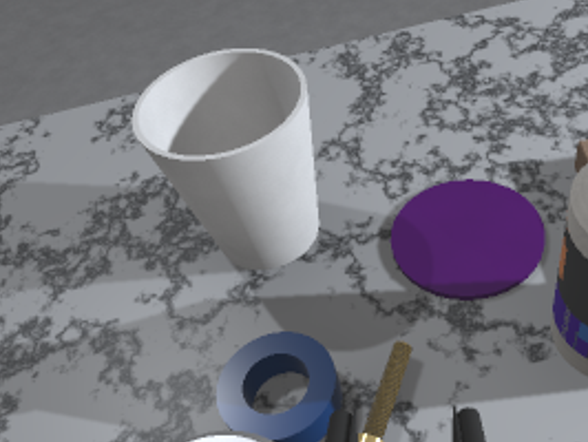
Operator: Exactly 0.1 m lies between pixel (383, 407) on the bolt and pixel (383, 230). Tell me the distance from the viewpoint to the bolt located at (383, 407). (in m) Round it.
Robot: 0.24
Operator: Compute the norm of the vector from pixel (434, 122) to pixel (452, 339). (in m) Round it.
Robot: 0.14
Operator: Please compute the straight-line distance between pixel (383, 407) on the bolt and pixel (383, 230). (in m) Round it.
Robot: 0.1
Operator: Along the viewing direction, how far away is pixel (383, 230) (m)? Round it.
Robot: 0.32
